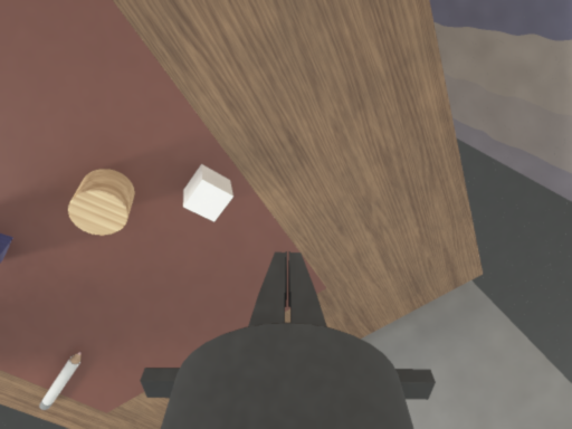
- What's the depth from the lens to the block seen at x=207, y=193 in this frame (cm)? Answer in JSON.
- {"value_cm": 28.9}
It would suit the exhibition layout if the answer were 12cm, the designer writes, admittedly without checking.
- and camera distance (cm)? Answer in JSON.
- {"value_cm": 28.9}
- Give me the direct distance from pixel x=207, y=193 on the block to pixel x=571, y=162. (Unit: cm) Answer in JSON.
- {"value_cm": 53.3}
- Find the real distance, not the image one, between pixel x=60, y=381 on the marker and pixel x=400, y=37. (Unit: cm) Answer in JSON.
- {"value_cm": 52.8}
